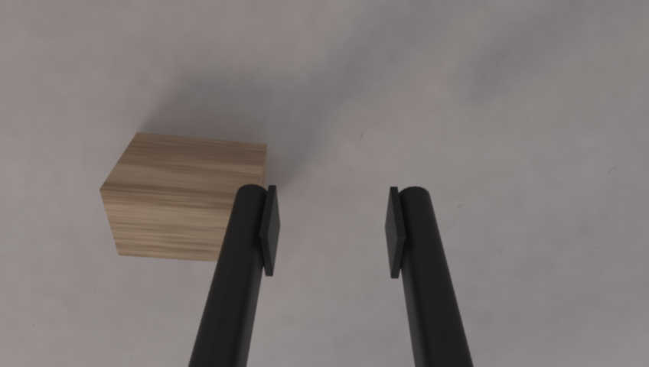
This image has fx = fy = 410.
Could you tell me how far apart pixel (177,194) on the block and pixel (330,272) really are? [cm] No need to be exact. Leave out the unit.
10
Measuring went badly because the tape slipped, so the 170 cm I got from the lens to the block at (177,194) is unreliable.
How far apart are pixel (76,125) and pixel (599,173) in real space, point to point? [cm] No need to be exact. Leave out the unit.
20
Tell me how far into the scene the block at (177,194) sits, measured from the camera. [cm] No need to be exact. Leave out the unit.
13
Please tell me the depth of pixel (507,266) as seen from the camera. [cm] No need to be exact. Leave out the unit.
20
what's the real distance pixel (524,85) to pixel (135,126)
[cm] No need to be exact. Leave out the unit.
14
